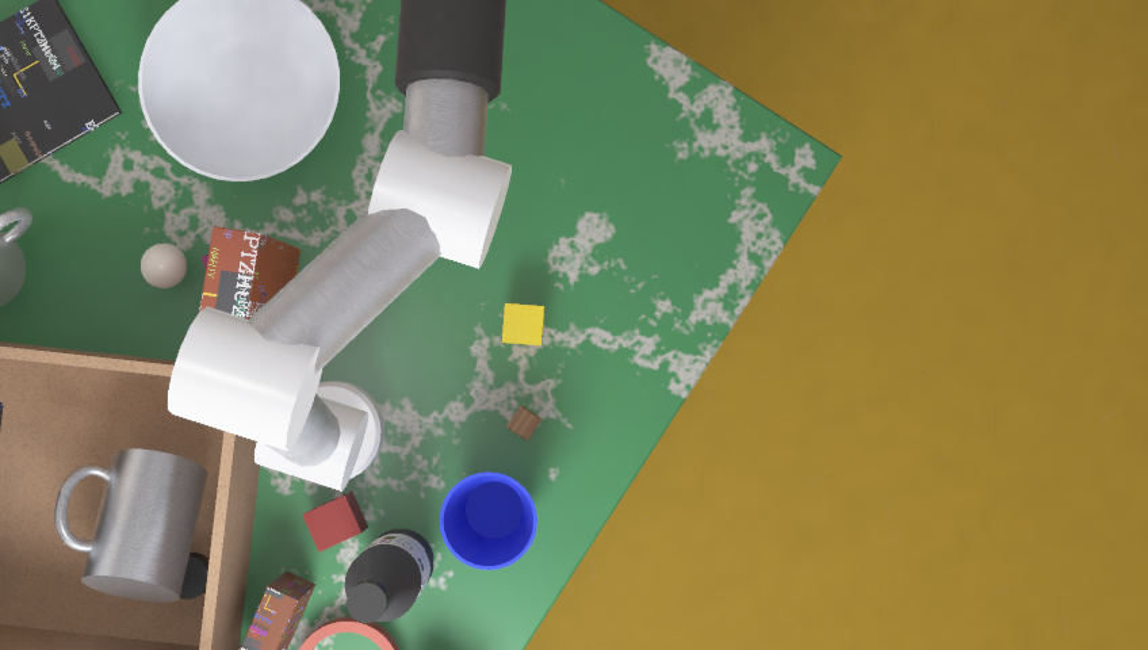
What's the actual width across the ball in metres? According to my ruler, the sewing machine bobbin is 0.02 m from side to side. 0.04
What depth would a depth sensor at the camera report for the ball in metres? 1.36
